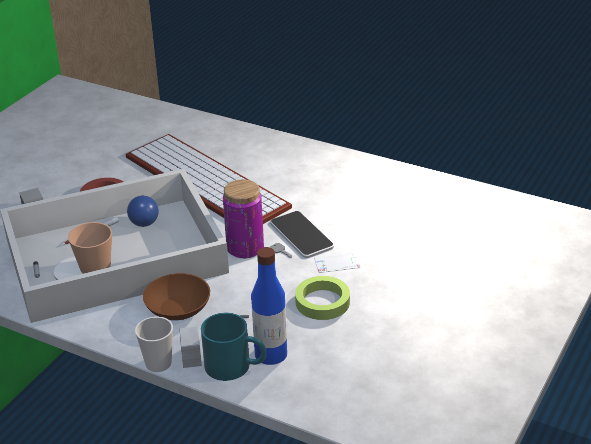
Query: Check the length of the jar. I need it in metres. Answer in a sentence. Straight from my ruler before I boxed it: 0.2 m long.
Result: The longest visible dimension of the jar is 0.2 m.
